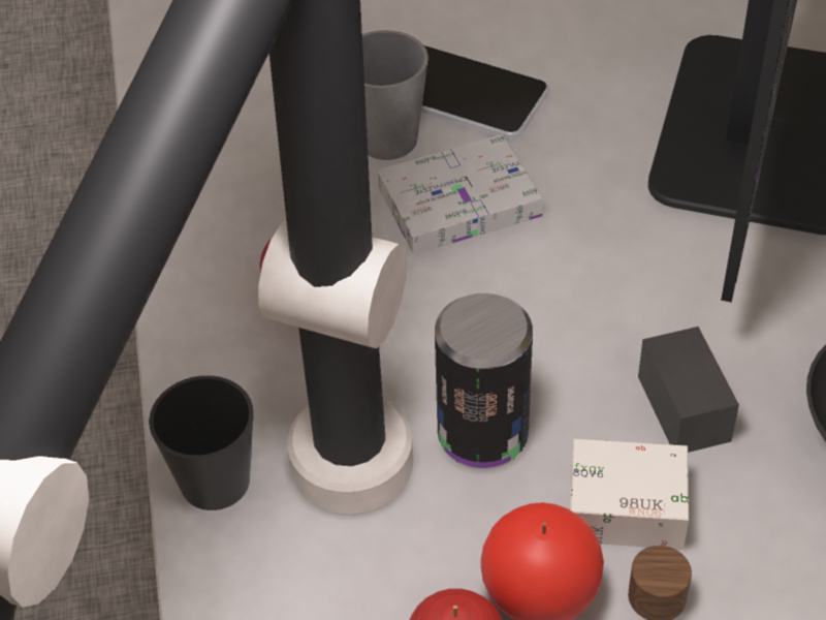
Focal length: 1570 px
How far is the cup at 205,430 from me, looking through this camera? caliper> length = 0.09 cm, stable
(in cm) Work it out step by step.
0.09 cm can't be right, so I'll go by the picture.
Actual span ~ 9.3 cm
Endpoints: (181, 380), (242, 496)
Apparent span = sqrt((242 - 181)**2 + (496 - 380)**2) = 131 px
Distance from the camera = focal length * actual span / apparent span = 1570 * 9.3 / 131 = 111.5 cm
